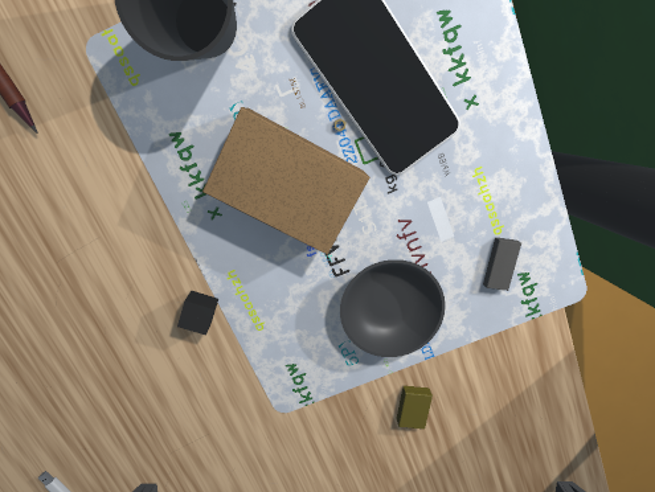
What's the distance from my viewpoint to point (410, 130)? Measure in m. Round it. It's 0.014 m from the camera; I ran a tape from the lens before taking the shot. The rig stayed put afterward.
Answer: About 0.43 m, going by the photo. Is 0.014 m a typo?
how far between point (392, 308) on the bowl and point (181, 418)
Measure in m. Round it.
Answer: 0.25 m.
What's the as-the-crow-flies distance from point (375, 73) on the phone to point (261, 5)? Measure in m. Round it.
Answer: 0.11 m.
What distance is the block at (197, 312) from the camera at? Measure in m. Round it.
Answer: 0.45 m.
